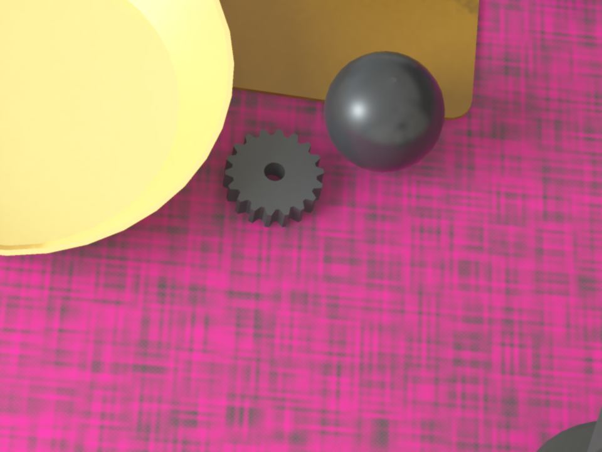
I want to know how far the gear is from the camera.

The depth at the gear is 1188 mm.

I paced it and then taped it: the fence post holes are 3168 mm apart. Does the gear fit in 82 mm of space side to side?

Yes

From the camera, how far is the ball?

Along the camera's viewing axis, the ball is 1162 mm out.

